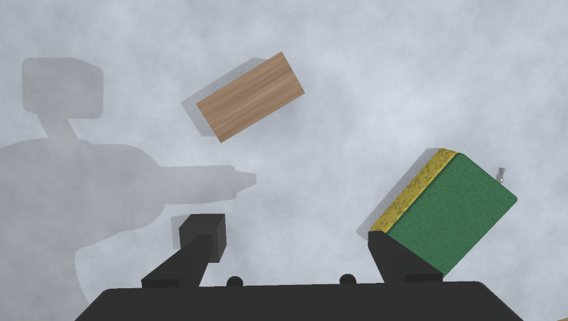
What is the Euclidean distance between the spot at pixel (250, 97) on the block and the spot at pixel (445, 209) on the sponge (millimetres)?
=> 184 millimeters
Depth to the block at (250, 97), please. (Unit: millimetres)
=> 211 millimeters
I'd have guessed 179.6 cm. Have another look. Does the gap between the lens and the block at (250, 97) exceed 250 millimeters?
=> nope
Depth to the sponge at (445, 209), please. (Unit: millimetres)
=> 243 millimeters
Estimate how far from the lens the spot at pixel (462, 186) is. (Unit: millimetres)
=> 239 millimeters
